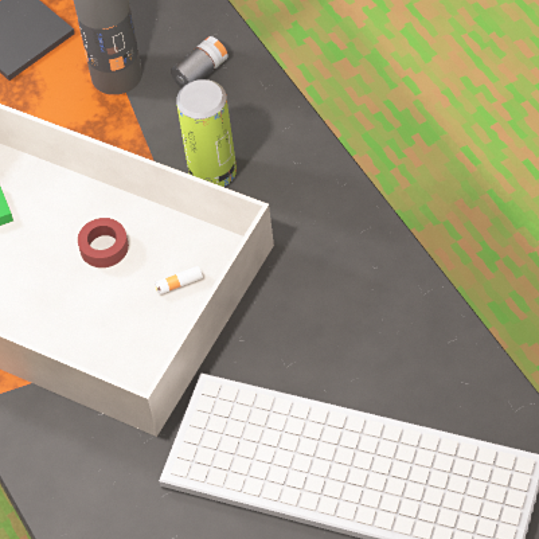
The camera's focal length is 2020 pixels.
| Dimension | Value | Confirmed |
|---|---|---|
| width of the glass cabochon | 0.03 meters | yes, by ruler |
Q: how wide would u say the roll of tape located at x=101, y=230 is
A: 0.05 meters
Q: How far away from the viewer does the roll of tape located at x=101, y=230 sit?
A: 2.2 meters
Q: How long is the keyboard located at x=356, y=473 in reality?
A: 0.36 meters
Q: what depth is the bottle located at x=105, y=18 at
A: 2.22 meters
